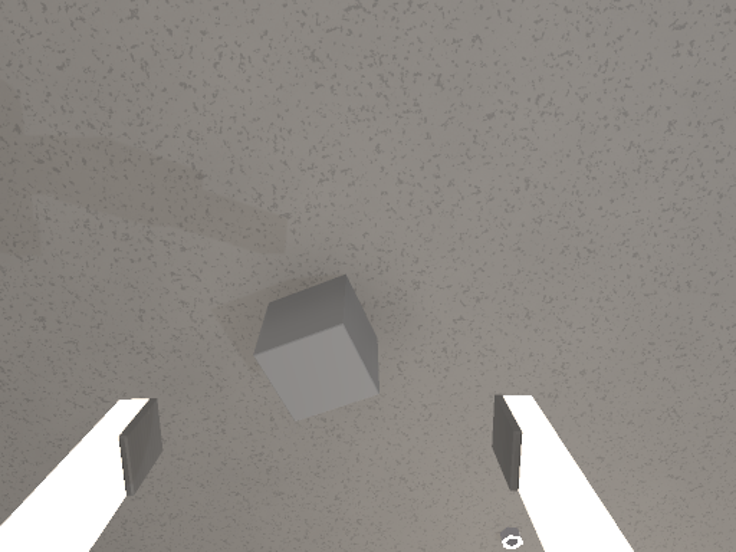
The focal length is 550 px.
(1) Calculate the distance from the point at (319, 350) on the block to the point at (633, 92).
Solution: Roughly 7.1 in
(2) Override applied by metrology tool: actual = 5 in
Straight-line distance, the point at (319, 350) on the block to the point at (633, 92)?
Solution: 5 in
